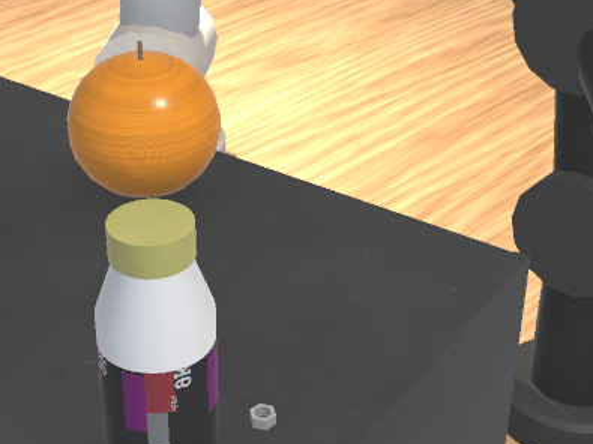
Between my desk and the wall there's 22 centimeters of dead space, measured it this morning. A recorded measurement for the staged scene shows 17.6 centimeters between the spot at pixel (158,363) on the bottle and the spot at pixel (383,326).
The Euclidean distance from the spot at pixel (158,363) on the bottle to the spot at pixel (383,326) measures 17.6 centimeters.
